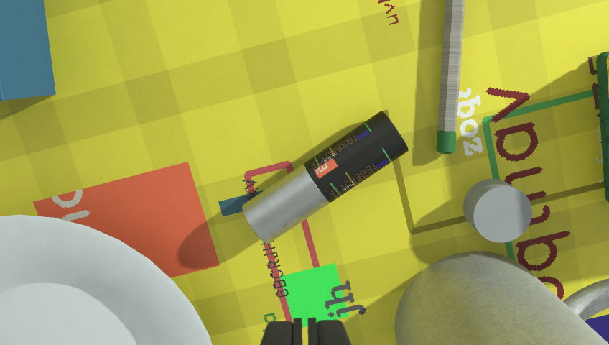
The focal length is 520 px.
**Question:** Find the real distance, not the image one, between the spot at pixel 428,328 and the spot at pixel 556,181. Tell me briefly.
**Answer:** Just about 8.2 cm.

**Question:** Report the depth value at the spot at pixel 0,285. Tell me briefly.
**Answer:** Looks like 21.3 cm.

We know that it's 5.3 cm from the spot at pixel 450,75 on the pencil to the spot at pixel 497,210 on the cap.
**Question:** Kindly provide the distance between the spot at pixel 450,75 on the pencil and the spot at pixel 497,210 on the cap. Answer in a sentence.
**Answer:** It comes to 5.3 cm.

